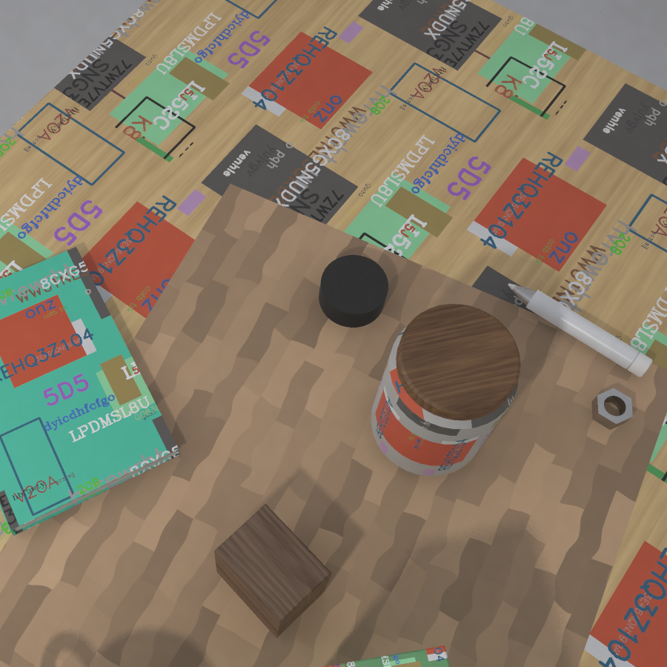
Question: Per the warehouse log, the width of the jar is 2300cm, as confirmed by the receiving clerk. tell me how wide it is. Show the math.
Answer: 2300cm can't be right, so I'll go by the picture.
Distance from the camera ≈ 62.6 cm
Opposite edges: (384, 369), (505, 411)
Size in pixels = sqrt((505 - 384)^2 + (411 - 369)^2) = 128 px
Focal length ≈ 940 px
Real size = distance from the camera * size in pixels / focal length = 62.6 * 128 / 940 = 8.5 cm
